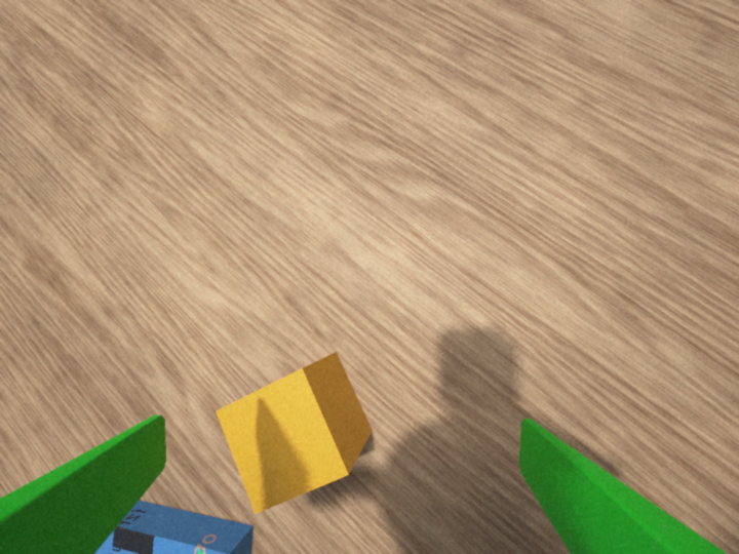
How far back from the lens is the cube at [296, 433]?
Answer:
13.9 cm
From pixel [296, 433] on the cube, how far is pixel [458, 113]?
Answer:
18.2 cm
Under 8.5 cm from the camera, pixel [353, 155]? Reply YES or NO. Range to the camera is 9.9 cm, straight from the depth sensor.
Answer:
NO
